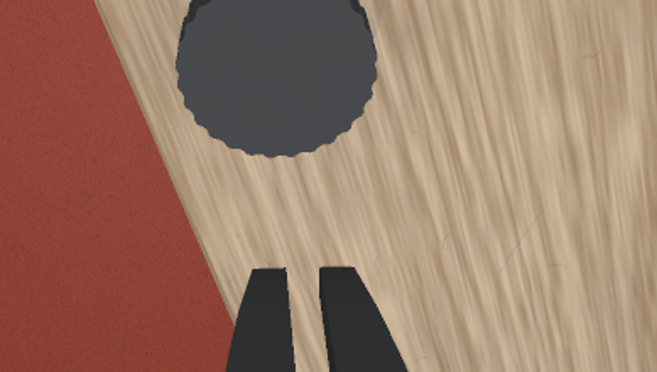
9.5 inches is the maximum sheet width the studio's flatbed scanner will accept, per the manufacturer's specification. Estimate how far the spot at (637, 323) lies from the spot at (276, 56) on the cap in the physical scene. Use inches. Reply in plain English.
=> 6.2 inches or so.
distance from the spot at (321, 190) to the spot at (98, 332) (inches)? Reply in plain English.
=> roughly 39.5 inches
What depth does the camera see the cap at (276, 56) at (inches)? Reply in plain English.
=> I'd estimate 8.4 inches.
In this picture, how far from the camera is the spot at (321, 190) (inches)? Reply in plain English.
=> I'd estimate 10.1 inches.
